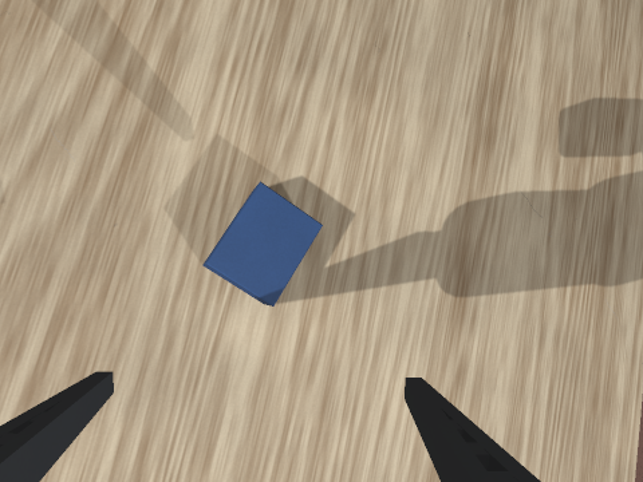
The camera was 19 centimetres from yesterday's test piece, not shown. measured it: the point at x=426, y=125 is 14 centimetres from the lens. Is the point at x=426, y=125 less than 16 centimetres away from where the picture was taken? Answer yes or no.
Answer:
yes
